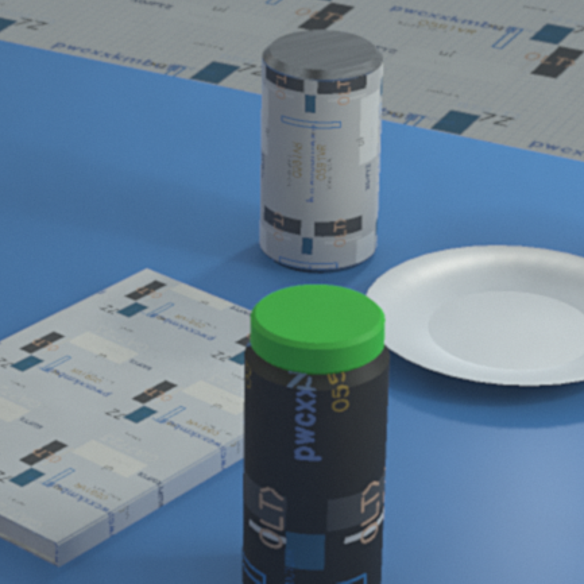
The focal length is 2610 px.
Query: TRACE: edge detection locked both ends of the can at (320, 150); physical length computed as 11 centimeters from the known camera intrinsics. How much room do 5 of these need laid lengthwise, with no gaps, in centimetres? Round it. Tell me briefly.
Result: That would be 55 centimeters.
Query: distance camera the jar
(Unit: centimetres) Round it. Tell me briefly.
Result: 90 centimeters.
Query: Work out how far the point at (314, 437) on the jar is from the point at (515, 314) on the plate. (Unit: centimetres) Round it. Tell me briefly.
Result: It comes to 27 centimeters.
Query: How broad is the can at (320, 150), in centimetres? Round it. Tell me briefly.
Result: 5 centimeters
